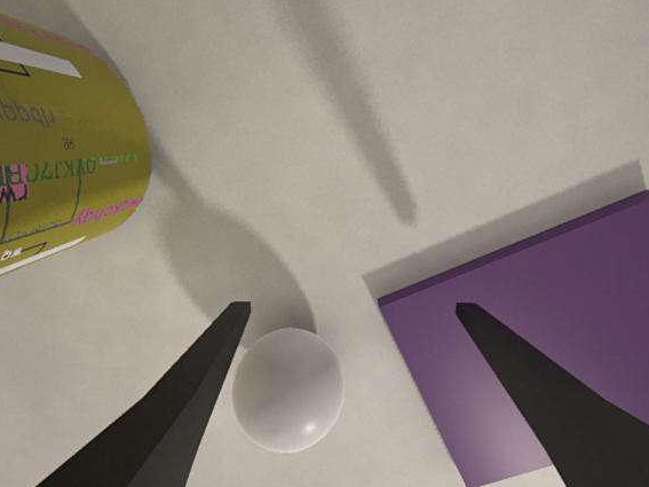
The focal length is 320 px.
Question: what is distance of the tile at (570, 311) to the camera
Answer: Roughly 5 inches

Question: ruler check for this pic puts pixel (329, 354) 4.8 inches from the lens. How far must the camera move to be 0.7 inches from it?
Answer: 4.1 inches

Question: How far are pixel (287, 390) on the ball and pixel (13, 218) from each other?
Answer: Roughly 3.4 inches

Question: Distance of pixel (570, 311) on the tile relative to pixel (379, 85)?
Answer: Roughly 4.5 inches

